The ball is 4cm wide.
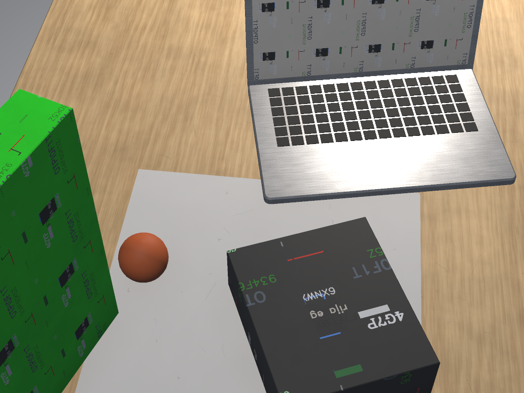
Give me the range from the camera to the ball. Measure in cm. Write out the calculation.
Real span ≈ 4.0 cm (from the question)
Endpoints: (118, 257), (168, 257)
Span in pixels = 168 − 118 = 50 px
Focal length ≈ 860 px
Distance = focal length × real span / span in pixels = 860 × 4.0 / 50 = 68.8 cm
